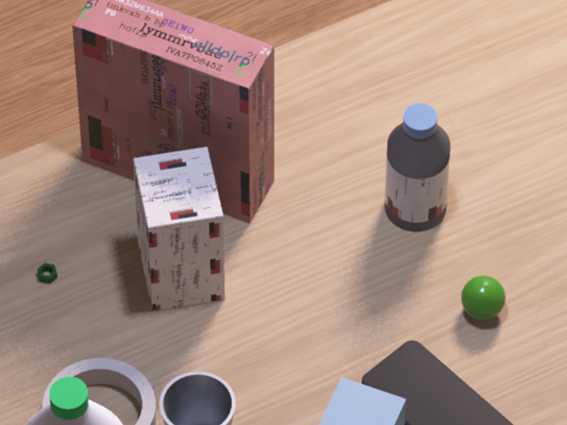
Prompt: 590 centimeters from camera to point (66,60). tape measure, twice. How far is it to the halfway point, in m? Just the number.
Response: 2.95

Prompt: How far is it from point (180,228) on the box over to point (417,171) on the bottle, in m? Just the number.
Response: 0.31

